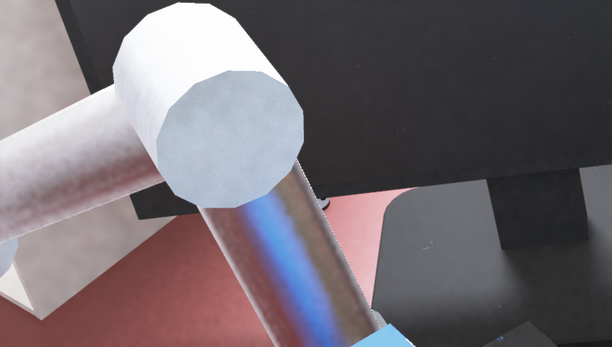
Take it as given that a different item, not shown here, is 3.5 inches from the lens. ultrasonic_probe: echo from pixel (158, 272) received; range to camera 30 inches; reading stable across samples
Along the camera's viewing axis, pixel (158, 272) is 30 inches out.
